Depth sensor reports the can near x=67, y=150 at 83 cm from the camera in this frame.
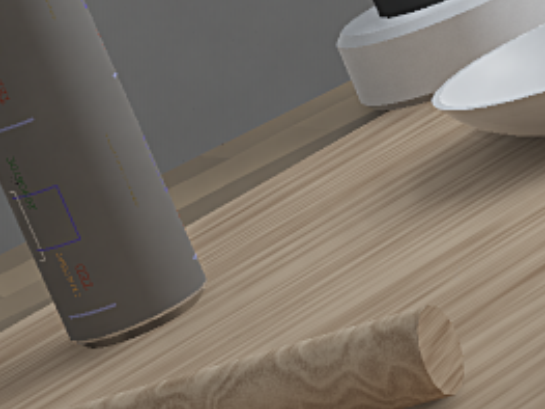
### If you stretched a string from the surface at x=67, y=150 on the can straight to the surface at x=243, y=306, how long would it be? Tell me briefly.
From the surface at x=67, y=150 on the can to the surface at x=243, y=306 it is 7.1 cm.

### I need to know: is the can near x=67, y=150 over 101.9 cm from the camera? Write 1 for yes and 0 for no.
0

